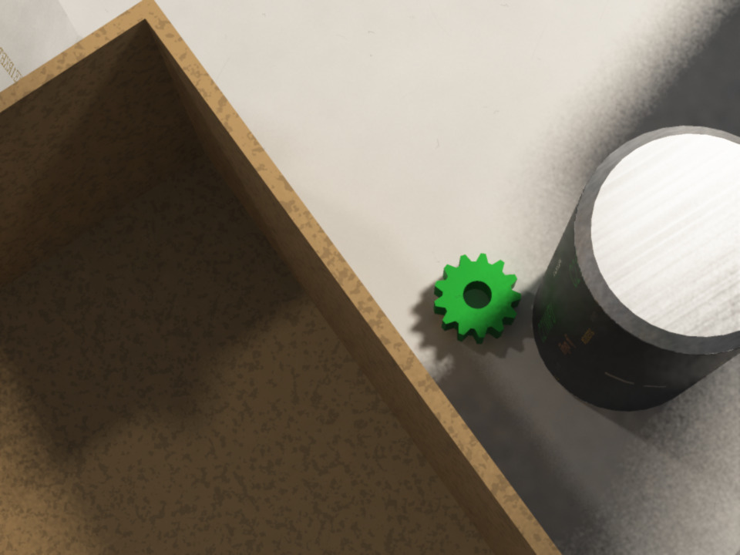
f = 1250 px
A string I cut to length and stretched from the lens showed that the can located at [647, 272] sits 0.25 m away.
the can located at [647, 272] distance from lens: 0.25 m
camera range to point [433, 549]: 0.323 m
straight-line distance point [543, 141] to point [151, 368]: 0.125 m
